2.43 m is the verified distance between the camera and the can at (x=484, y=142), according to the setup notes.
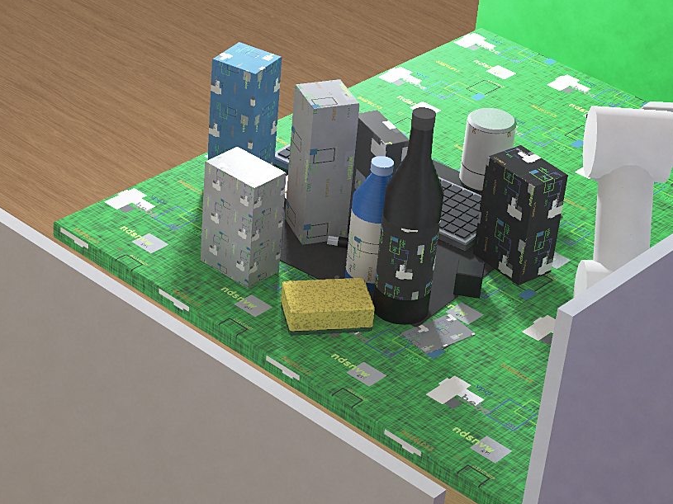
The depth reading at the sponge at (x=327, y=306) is 2.15 m.
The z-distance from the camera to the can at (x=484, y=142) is 2.43 m.
